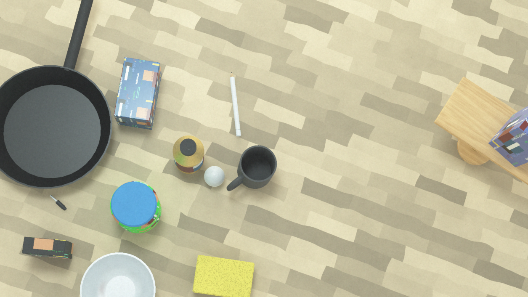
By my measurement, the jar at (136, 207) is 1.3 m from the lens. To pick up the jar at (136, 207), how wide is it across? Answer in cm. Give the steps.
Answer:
Distance from the camera ≈ 130.0 cm (from the question)
Endpoints: (117, 188), (154, 225)
Apparent size = √((154 − 117)² + (225 − 188)²) = 52 px
Focal length ≈ 720 px
Actual size = distance from the camera × apparent size ÷ focal length = 130.0 × 52 ÷ 720 = 9.4 cm
